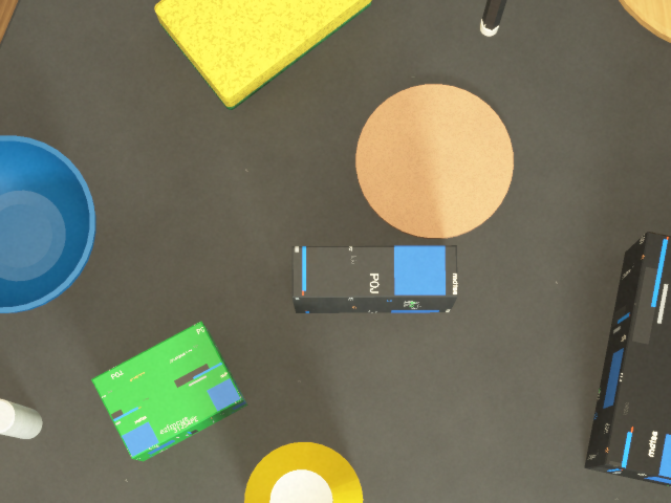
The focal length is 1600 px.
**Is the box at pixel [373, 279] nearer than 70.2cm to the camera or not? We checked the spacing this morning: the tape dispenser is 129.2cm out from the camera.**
No

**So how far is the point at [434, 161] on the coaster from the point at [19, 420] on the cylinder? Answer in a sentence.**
As the crow flies, the point at [434, 161] on the coaster to the point at [19, 420] on the cylinder is 27.8cm.

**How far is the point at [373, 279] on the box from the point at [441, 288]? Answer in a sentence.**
Measured in 3D, the distance from the point at [373, 279] on the box to the point at [441, 288] is 3.7cm.

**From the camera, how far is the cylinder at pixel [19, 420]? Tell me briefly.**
The cylinder at pixel [19, 420] sits 84.6cm from the camera.

